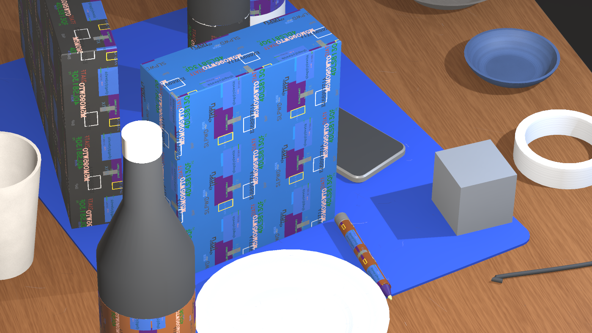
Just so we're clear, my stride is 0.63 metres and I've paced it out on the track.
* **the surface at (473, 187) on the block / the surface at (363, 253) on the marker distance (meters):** 0.12
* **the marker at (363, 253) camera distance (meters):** 1.9
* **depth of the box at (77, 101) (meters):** 1.85
